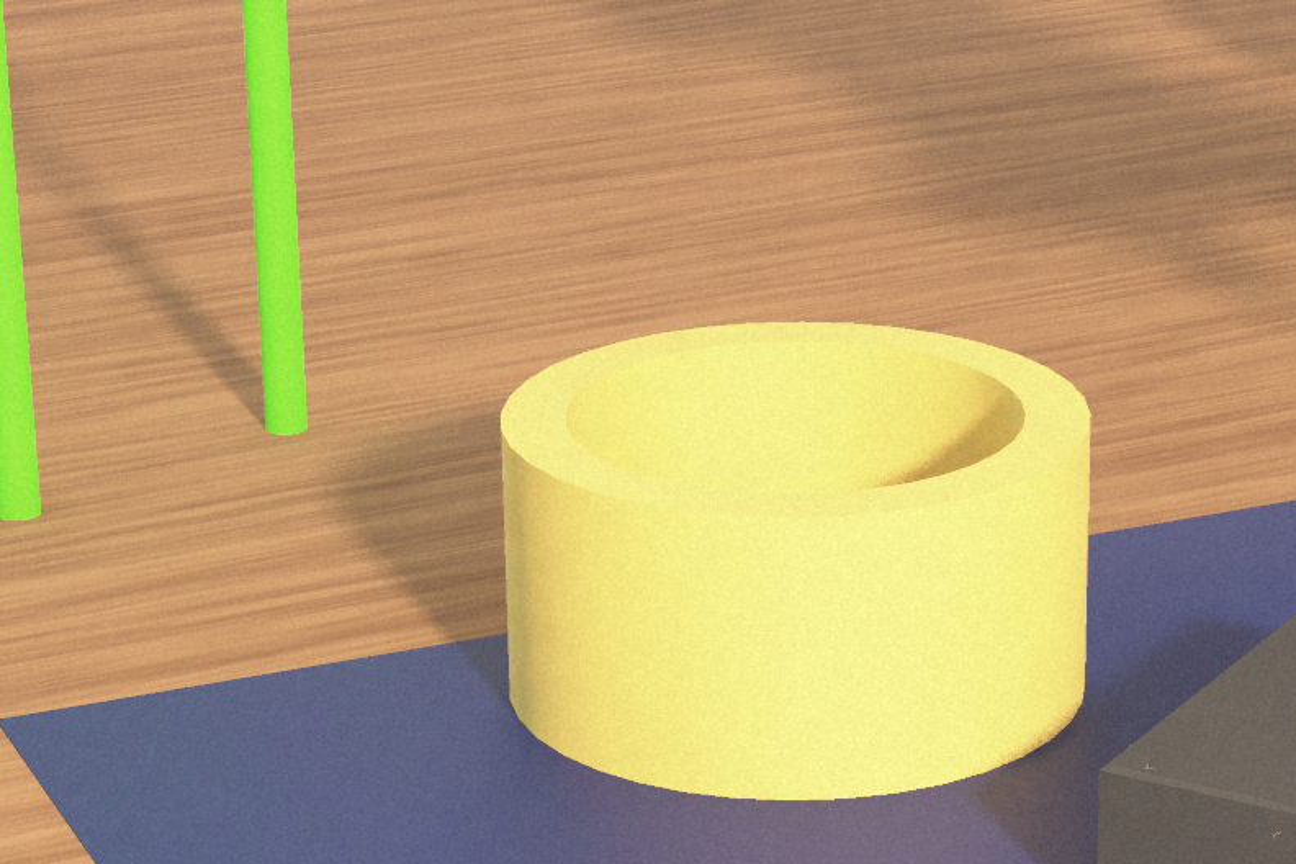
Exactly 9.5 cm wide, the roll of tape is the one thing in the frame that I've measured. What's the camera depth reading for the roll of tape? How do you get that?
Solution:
Real span ≈ 9.5 cm (from the question)
Edges: (506, 561), (1087, 561)
Apparent span = 1087 - 506 = 581 px
Focal length ≈ 4290 px
Depth = focal length * real span / apparent span = 4290 * 9.5 / 581 = 70.1 cm
